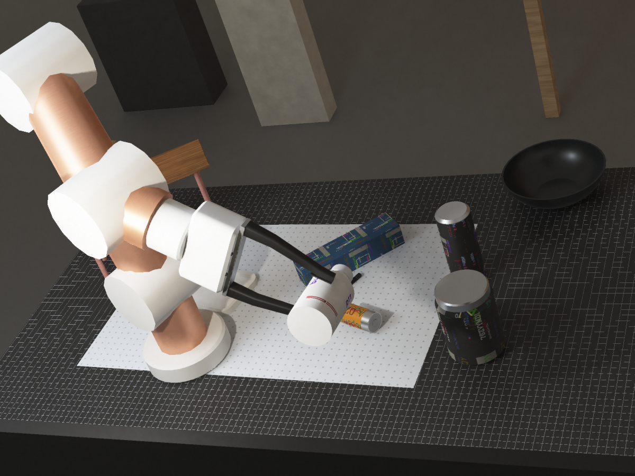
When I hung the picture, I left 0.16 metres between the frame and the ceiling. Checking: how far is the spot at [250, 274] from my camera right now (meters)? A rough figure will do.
It's 1.9 metres away.
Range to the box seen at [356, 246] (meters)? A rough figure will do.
I'd say 1.8 metres.
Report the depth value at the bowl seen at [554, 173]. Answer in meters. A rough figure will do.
Roughly 1.9 metres.
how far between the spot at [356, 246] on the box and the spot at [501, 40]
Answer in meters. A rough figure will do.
They're about 2.3 metres apart.
